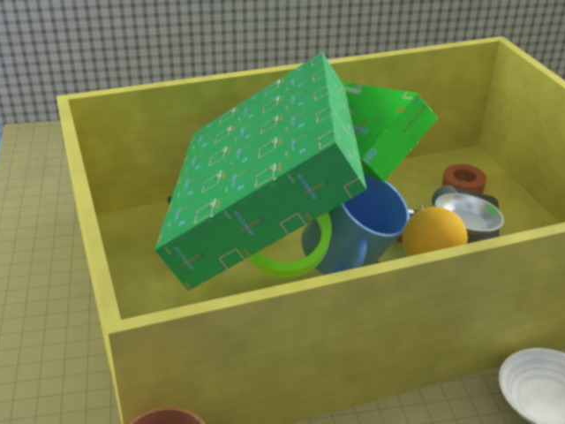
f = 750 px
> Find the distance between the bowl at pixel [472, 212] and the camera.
It's roughly 85.7 cm from the lens.
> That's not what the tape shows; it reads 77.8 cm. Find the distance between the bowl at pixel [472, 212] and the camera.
It's 77.8 cm, as stated.
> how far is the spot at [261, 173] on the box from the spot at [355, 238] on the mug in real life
Straight line: 14.8 cm.
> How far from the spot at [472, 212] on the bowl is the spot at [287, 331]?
Straight line: 29.4 cm.
